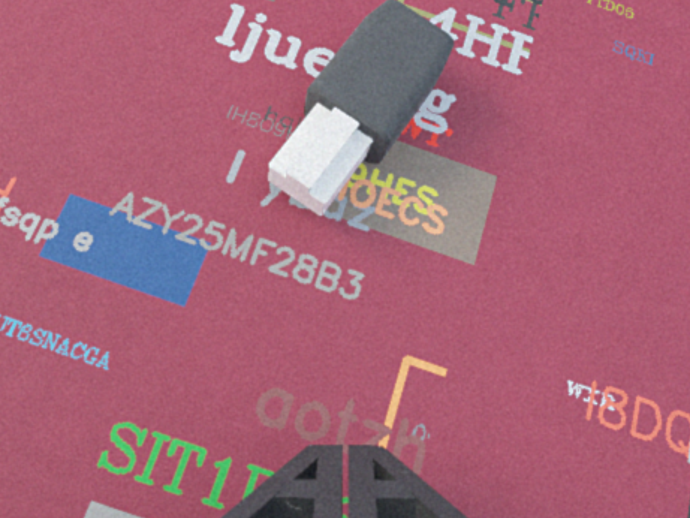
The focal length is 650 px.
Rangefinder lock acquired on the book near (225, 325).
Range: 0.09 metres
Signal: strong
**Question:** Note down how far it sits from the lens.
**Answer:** 0.09 metres.

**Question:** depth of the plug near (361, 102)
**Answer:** 0.09 metres.

